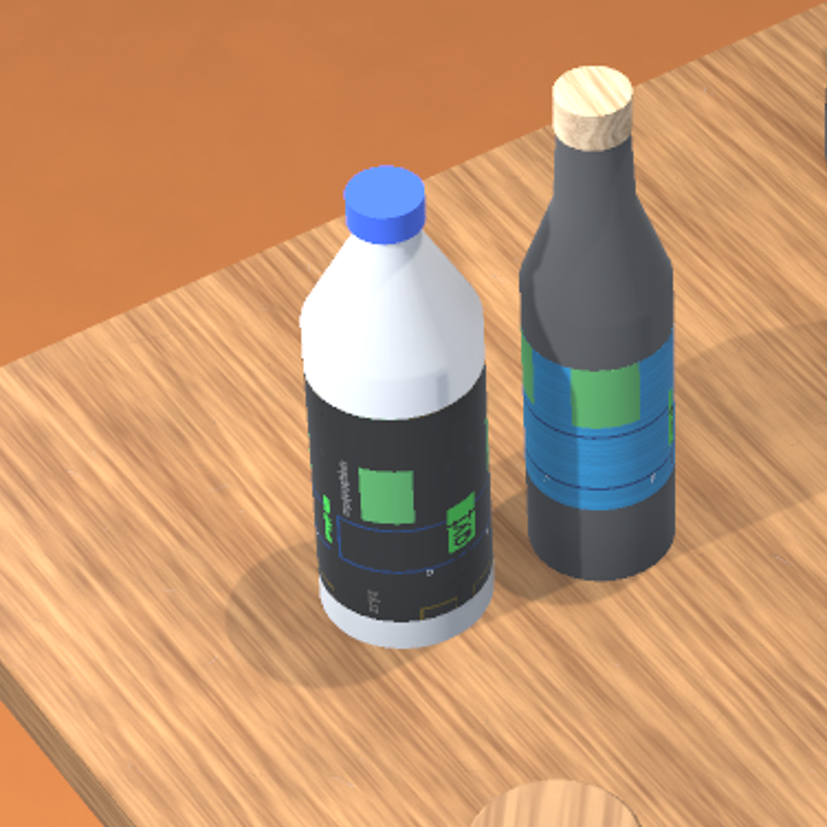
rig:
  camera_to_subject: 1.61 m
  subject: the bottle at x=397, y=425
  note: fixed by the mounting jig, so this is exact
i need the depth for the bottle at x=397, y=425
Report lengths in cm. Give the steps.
Distance = 161.0 cm (from the question)
There's nothing to calculate: the depth is 161.0 cm.
